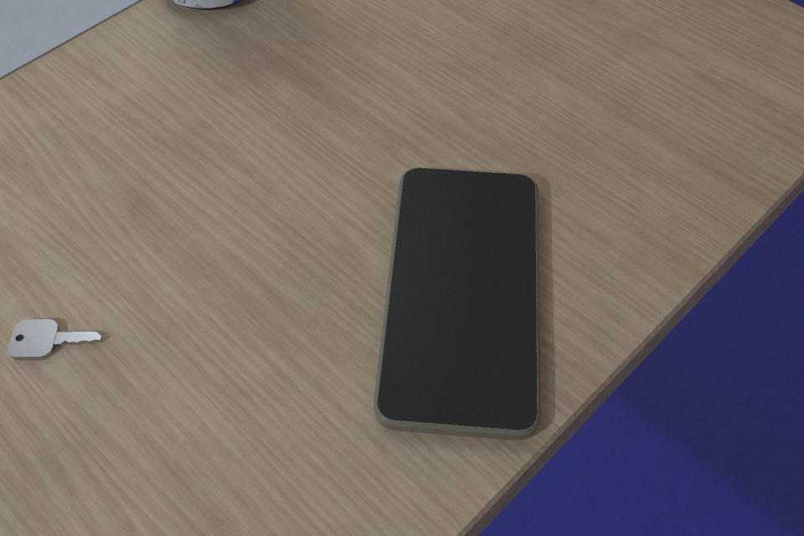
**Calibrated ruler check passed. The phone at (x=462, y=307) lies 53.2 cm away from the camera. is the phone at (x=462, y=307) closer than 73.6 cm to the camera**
yes

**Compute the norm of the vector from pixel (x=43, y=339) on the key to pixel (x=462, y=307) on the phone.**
26.1 cm

